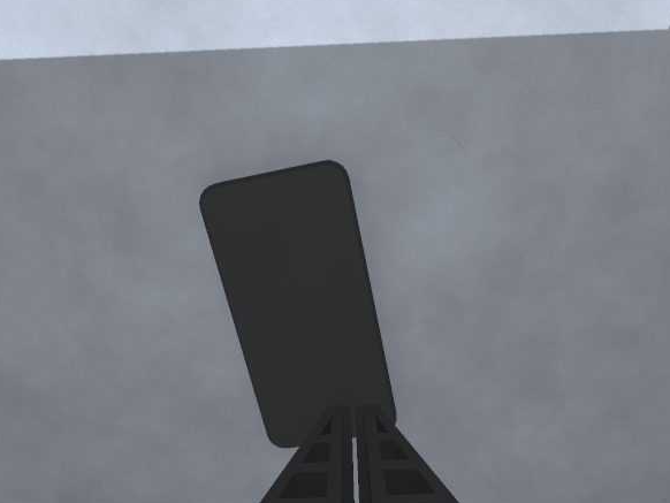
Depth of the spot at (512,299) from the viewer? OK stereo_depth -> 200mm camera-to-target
200mm.

